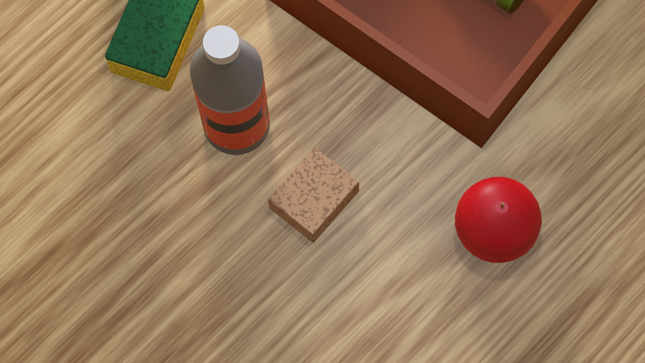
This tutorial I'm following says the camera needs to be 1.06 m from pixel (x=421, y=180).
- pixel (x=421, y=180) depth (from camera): 1.43 m
